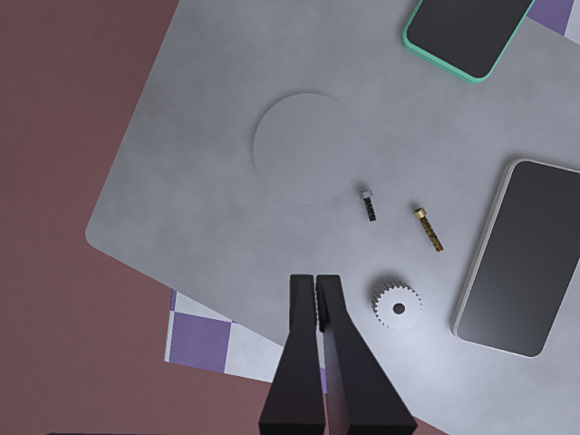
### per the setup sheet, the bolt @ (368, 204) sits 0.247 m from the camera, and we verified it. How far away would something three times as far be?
0.741 m.

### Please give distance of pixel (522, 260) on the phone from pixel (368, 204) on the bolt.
0.153 m.

